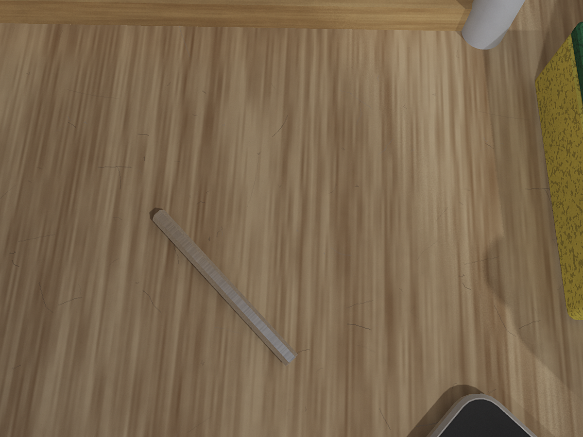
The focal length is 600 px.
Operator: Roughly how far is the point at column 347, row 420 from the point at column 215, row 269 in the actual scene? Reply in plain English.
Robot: approx 7 cm
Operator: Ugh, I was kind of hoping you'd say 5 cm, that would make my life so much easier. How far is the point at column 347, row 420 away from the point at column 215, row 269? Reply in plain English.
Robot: About 7 cm apart.
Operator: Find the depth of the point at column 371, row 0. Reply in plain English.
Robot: 25 cm from the camera.
